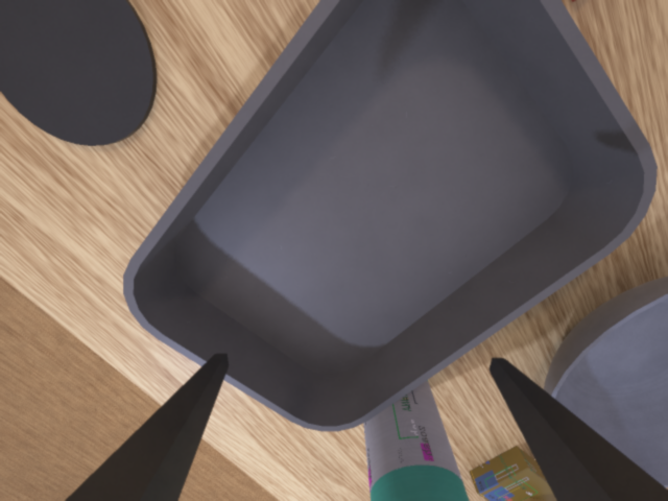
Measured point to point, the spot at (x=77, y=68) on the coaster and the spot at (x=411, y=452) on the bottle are 276 mm apart.
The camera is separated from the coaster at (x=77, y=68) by 159 mm.
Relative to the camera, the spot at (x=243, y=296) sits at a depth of 216 mm.
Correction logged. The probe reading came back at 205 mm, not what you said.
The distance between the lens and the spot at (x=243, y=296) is 205 mm.
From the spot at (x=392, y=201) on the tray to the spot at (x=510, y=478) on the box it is 264 mm.
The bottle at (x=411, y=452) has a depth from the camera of 161 mm.
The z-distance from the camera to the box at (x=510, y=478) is 257 mm.
